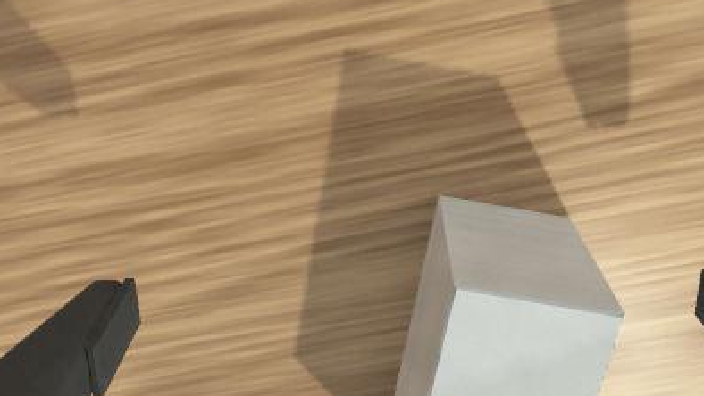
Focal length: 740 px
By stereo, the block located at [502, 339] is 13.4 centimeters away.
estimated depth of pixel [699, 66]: 15.7 centimeters
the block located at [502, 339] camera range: 13.4 centimeters
